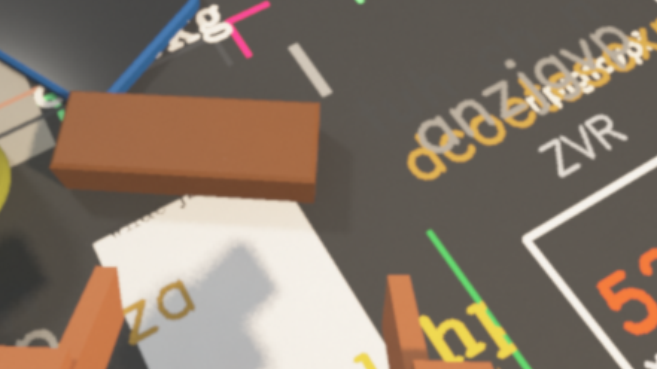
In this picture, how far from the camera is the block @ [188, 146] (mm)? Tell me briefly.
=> Roughly 211mm.
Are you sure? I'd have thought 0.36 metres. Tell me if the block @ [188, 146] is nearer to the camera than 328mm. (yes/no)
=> yes
